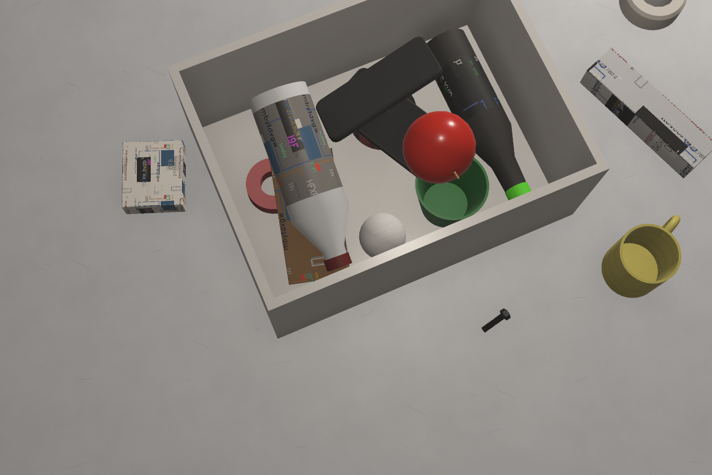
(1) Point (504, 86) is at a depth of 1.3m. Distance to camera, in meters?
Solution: 1.3m from the camera.
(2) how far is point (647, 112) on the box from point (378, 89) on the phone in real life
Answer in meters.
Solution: 0.378m
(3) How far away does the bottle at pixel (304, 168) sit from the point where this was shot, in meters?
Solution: That's 1.108m.
